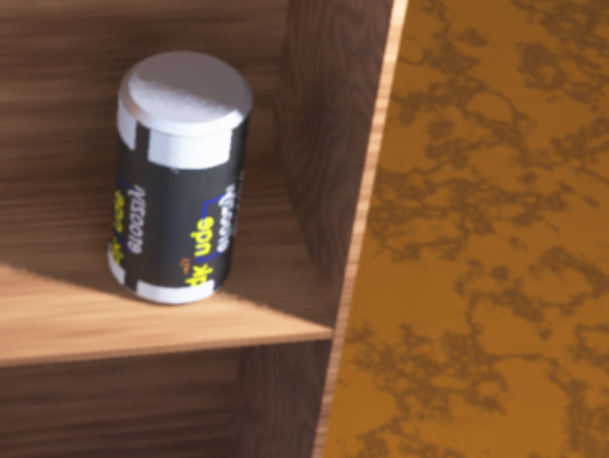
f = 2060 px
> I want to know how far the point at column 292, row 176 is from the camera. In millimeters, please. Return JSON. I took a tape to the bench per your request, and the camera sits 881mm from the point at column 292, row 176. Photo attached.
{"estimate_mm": 881}
